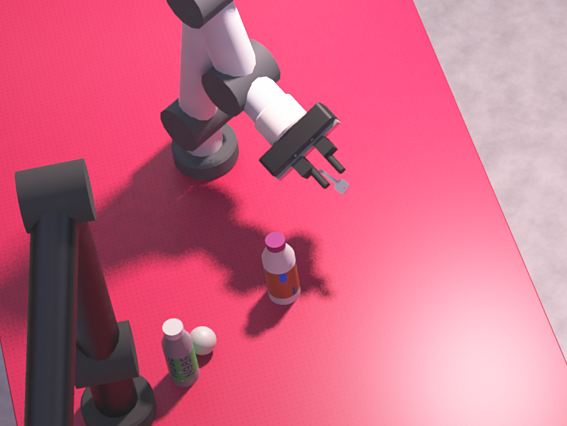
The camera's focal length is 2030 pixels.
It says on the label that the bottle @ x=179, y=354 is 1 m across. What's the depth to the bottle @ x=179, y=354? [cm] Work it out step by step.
1 m can't be right, so I'll go by the picture.
True size ≈ 4.5 cm
Edge pixels: (164, 356), (193, 349)
Size in the image = √((193 − 164)² + (356 − 349)²) = 30 px
Distance = focal length × true size ÷ size in the image = 2030 × 4.5 ÷ 30 = 304.5 cm
